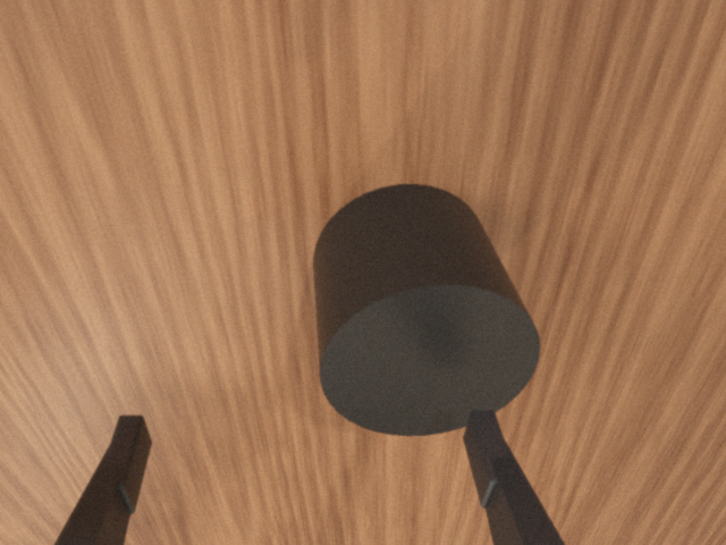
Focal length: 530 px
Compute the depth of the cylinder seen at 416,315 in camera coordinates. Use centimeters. 12
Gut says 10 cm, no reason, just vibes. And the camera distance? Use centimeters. 12
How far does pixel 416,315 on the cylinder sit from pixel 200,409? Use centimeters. 12
